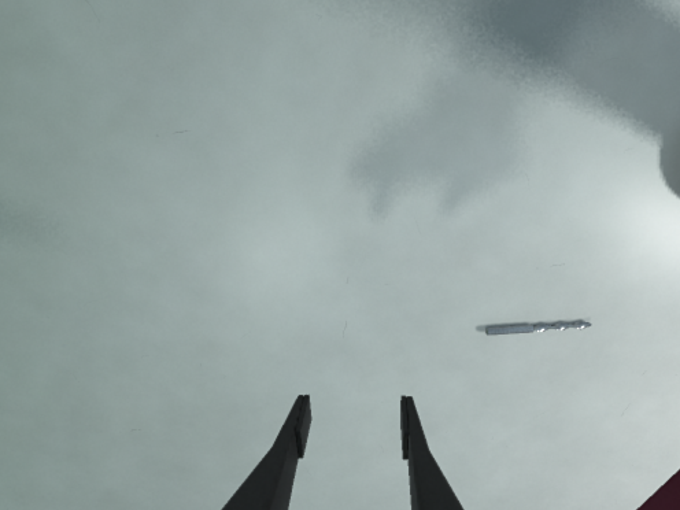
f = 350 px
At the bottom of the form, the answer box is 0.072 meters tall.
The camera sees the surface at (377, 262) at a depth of 0.243 meters.
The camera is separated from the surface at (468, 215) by 0.225 meters.
